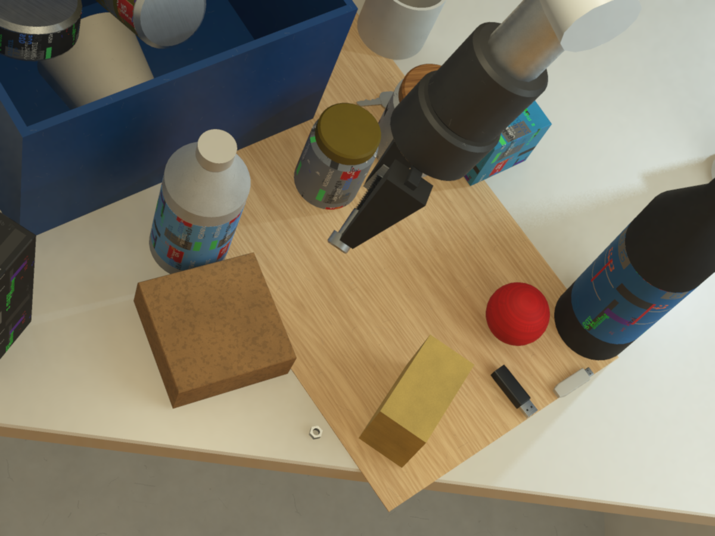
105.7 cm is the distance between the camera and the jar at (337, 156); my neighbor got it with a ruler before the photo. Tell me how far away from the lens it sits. The depth is 105.7 cm.
